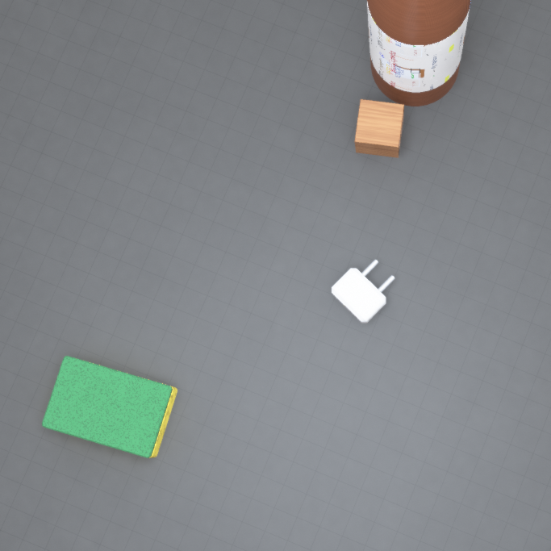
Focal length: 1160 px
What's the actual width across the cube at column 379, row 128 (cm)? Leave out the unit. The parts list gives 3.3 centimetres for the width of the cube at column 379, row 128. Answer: 3.3
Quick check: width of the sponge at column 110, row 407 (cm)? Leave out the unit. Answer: 5.3
